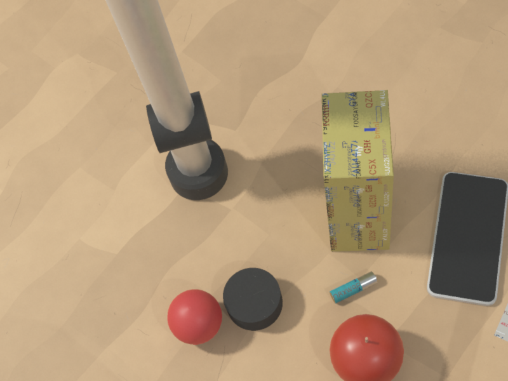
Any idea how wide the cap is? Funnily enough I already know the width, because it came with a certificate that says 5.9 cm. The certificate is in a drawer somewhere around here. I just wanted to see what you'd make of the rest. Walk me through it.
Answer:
Real span = 5.9 cm (as stated)
No estimate is needed, so the answer is 5.9 cm.
